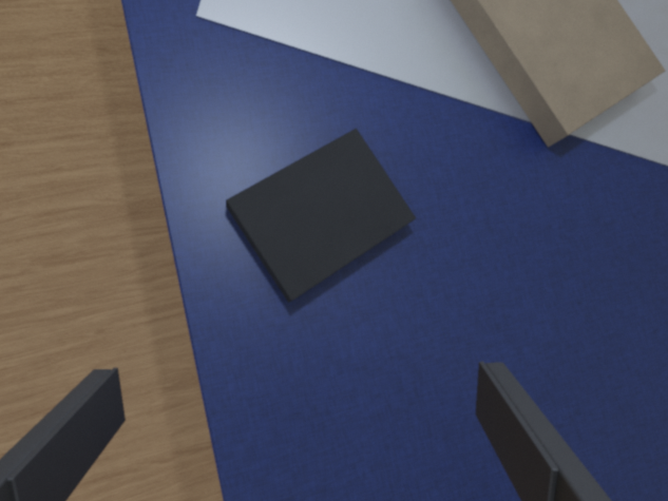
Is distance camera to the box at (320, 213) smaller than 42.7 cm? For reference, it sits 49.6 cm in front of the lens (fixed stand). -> no
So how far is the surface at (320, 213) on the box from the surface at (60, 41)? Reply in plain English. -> Straight-line distance, the surface at (320, 213) on the box to the surface at (60, 41): 163.7 cm.
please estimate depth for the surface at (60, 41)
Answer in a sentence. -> Along the camera's viewing axis, the surface at (60, 41) is 160.3 cm out.
